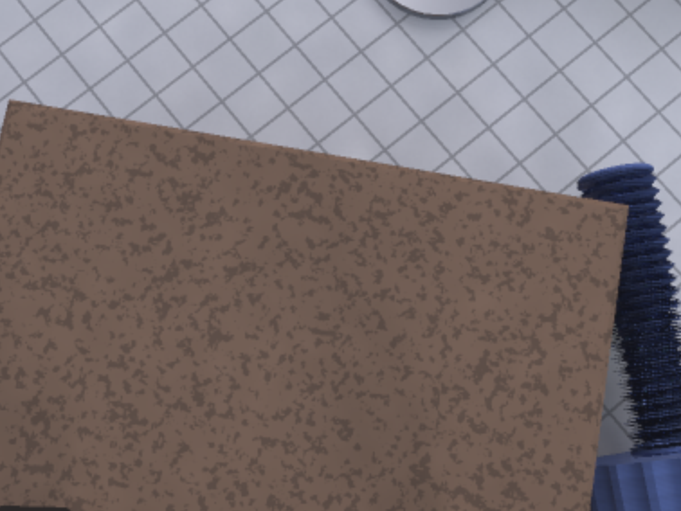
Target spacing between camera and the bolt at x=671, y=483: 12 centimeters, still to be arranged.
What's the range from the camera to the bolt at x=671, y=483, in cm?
13 centimeters
